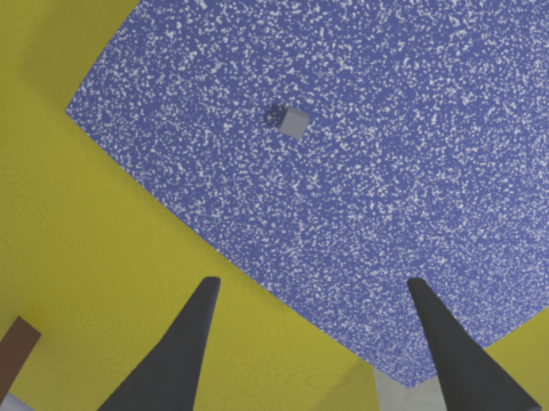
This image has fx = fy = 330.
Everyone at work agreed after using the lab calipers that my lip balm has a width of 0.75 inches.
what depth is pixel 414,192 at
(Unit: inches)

approximately 17.5 inches

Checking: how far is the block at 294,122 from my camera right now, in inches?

approximately 15 inches

